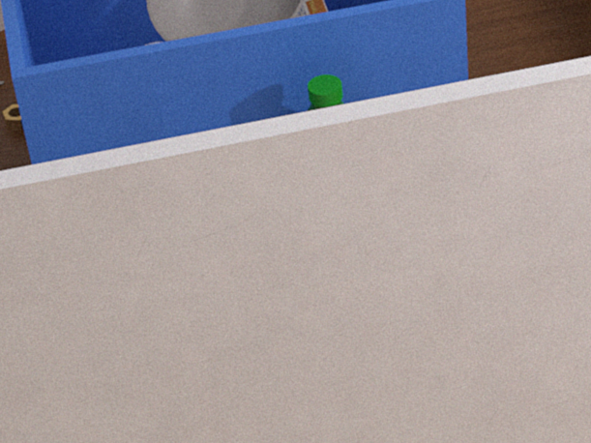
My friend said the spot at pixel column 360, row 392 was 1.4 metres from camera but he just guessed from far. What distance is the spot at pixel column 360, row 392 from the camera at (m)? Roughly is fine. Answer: 1.5
